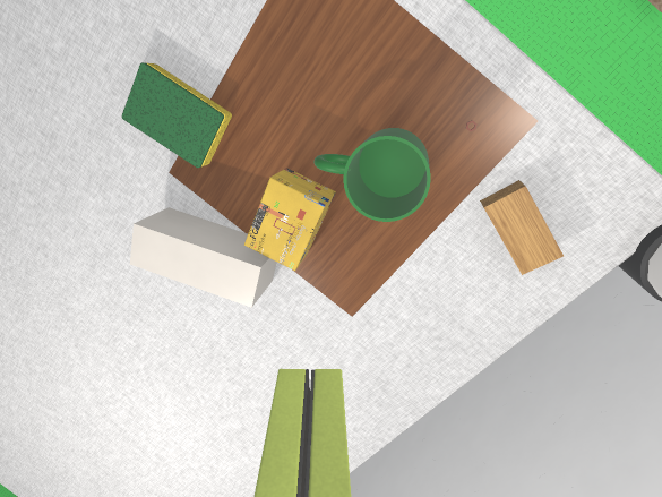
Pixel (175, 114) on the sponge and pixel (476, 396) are 832 millimeters apart.
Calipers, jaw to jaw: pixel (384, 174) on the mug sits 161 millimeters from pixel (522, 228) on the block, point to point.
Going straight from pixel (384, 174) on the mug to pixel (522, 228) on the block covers 161 millimeters.
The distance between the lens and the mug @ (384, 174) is 501 millimeters.
